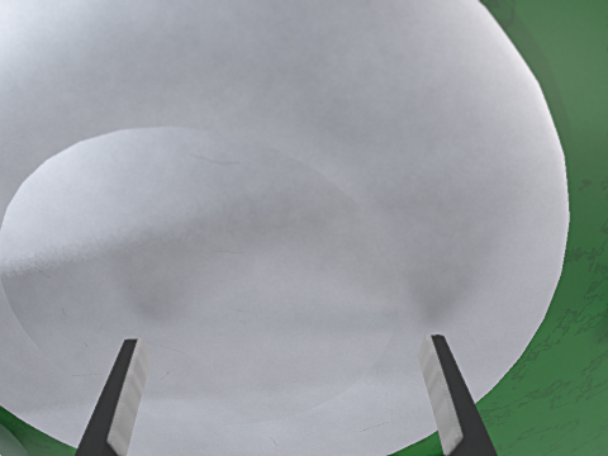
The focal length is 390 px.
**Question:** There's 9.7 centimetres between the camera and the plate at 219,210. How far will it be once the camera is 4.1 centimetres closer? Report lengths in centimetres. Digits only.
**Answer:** 5.6

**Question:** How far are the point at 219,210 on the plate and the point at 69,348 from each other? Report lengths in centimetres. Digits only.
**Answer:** 9.2

